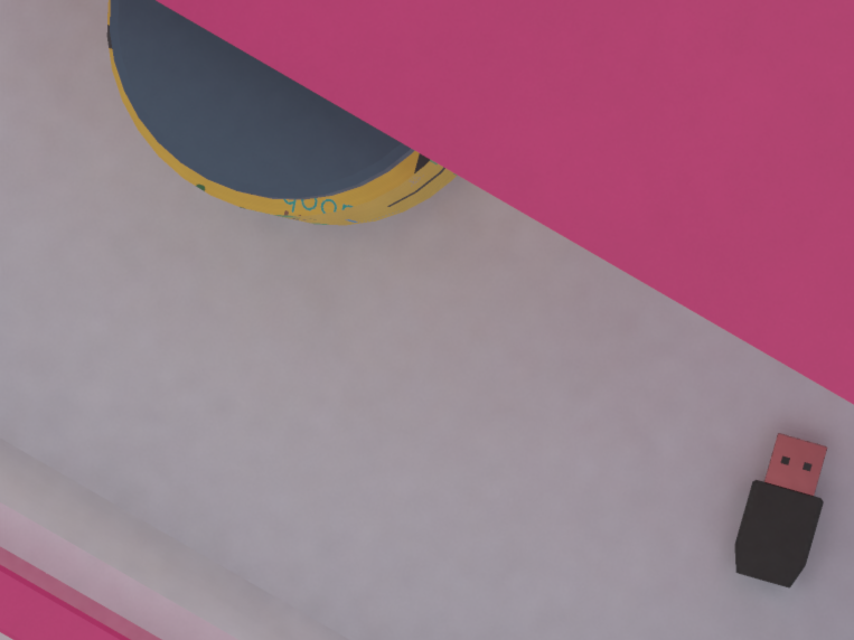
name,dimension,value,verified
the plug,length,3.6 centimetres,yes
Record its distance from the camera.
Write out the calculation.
Actual size = 3.6 cm (given)
Edge pixels: (762, 580), (802, 440)
Apparent size = √((802 − 762)² + (580 − 440)²) = 146 px
Focal length ≈ 4150 px
Distance = focal length × actual size / apparent size = 4150 × 3.6 / 146 = 102.3 cm
